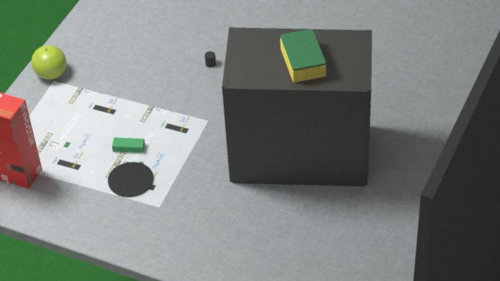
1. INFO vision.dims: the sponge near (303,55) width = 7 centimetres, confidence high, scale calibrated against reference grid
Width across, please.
7 centimetres
